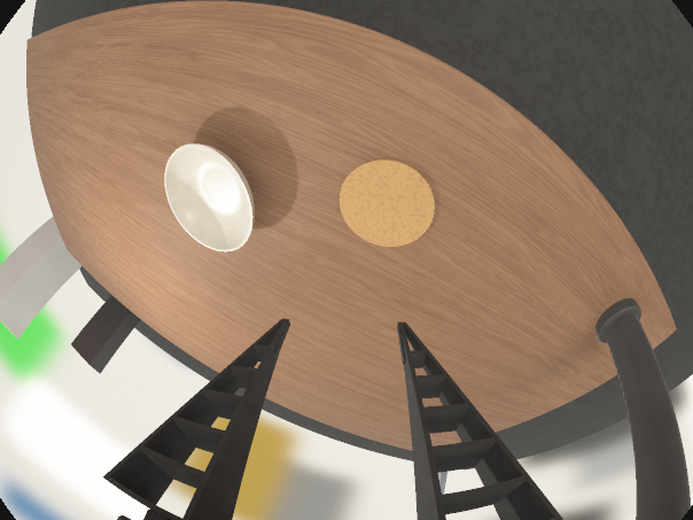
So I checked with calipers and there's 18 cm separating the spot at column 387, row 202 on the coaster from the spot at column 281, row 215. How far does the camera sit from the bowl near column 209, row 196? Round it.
around 44 cm
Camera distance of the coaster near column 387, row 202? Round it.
around 36 cm
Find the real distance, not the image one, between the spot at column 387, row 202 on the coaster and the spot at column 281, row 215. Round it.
18 cm
